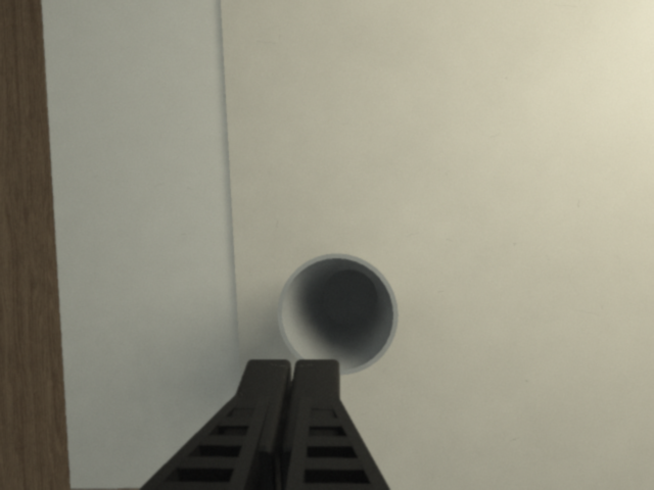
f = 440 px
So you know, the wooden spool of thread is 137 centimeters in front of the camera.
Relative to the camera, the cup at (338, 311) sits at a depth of 38 centimeters.
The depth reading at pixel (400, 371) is 38 centimeters.
